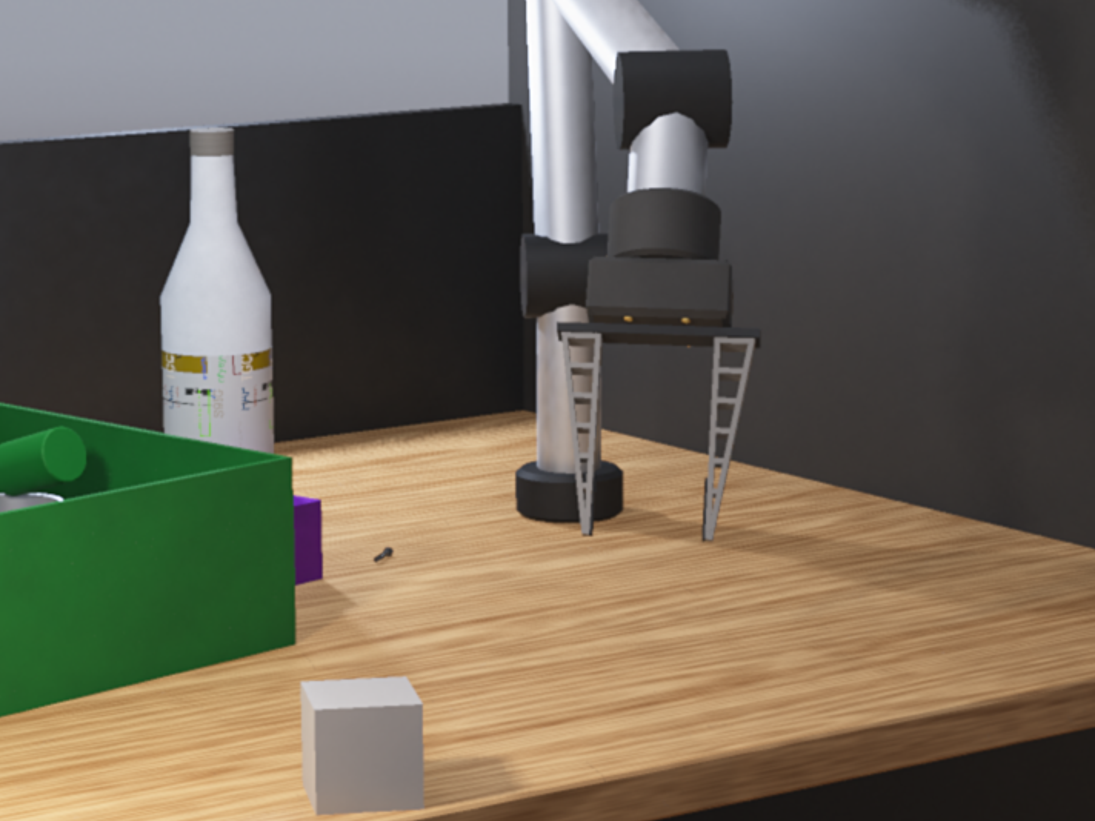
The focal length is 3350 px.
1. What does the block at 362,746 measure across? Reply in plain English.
Approximately 6 cm.
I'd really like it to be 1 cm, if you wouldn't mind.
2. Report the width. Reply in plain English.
6 cm, roughly.
